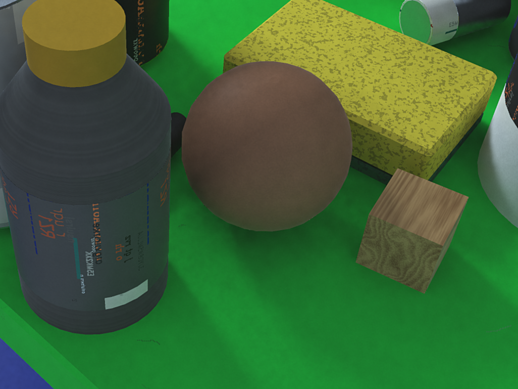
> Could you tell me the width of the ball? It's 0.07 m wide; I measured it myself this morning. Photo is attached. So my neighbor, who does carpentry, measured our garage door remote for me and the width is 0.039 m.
0.07 m.
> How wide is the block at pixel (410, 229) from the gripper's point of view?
0.03 m.
